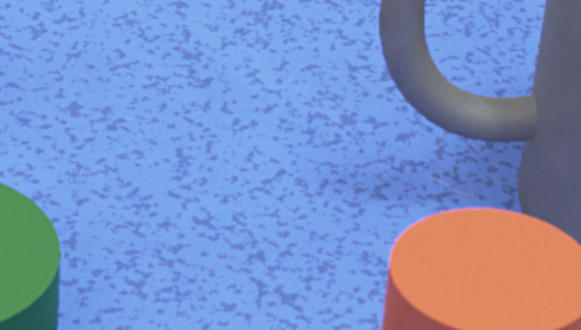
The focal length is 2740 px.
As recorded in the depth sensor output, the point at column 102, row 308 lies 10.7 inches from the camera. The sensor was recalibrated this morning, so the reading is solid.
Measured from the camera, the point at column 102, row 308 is 10.7 inches away.
